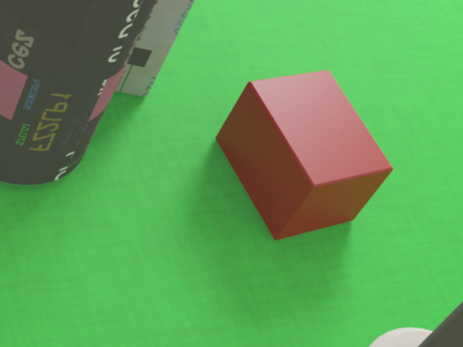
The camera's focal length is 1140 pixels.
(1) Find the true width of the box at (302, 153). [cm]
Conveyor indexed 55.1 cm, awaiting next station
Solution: 6.3cm wide.
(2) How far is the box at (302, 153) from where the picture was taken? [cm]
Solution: Its depth is about 50.4cm.
